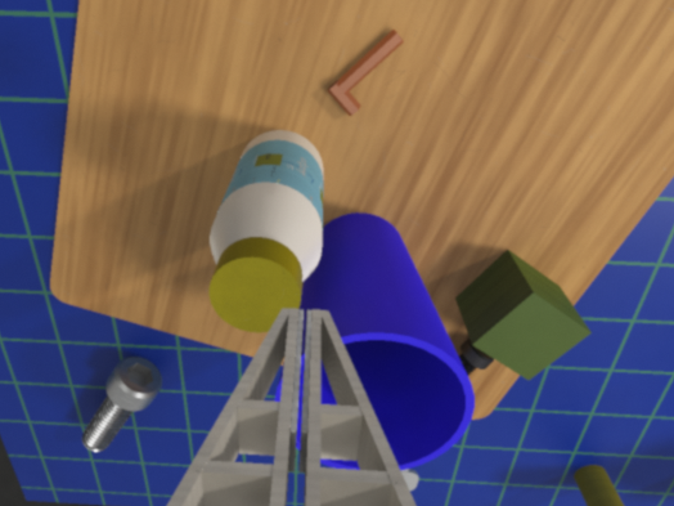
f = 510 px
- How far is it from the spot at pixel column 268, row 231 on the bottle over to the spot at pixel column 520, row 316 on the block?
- 14.5 cm.
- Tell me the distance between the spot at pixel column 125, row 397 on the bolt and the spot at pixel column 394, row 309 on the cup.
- 19.8 cm.
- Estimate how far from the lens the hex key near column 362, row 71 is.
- 22.7 cm.
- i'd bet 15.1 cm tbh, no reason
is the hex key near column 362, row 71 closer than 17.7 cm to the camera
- No.
